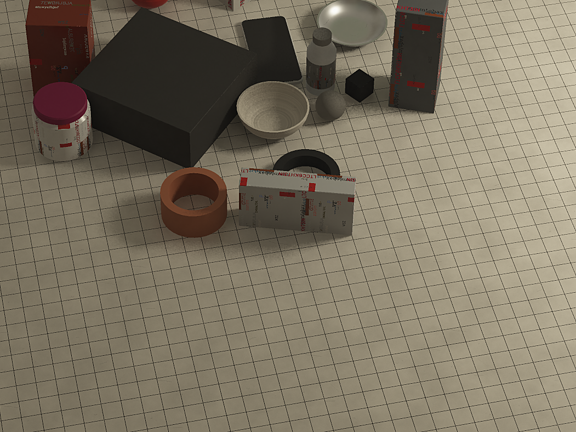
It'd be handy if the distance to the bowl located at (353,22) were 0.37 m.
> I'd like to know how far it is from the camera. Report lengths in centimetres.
Looks like 317 centimetres.
